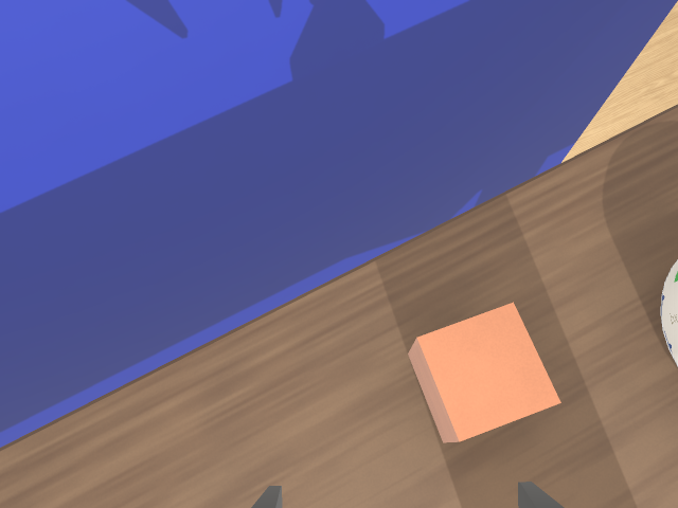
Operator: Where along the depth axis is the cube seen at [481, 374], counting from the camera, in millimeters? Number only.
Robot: 196
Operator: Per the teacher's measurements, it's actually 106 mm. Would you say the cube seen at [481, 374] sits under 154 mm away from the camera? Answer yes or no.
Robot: yes
